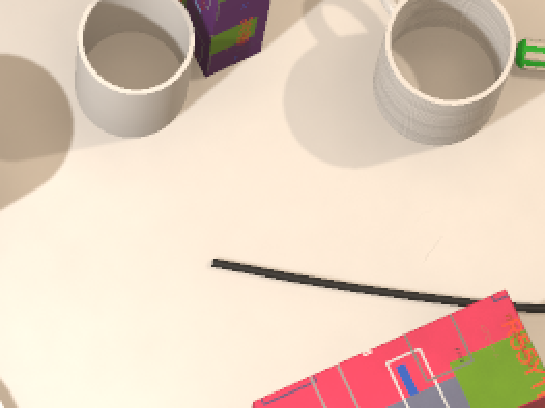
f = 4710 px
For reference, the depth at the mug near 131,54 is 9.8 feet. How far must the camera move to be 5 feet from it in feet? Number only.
4.8
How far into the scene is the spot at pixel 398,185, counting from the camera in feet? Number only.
9.8
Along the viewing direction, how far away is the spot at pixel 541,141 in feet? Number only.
9.8
